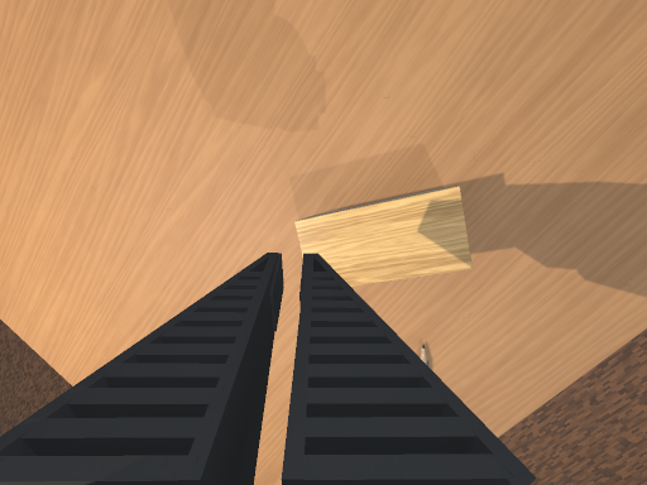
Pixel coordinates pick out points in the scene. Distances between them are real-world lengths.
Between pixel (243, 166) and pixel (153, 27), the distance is 14 centimetres.
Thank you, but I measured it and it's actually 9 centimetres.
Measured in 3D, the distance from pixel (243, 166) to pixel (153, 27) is 9 centimetres.
